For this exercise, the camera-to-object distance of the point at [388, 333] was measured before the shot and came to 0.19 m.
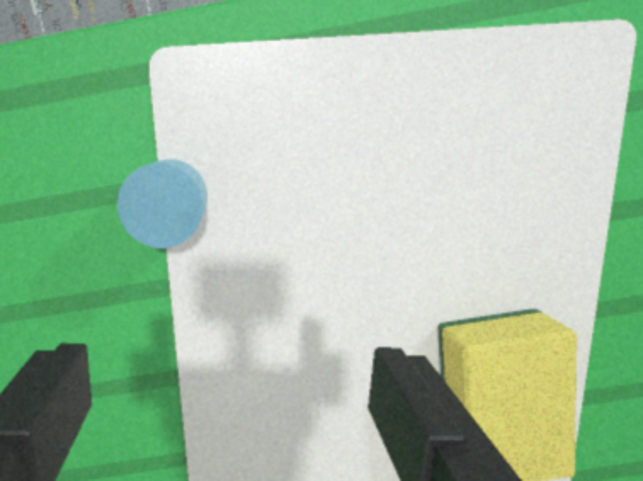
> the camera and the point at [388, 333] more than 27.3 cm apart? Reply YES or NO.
NO
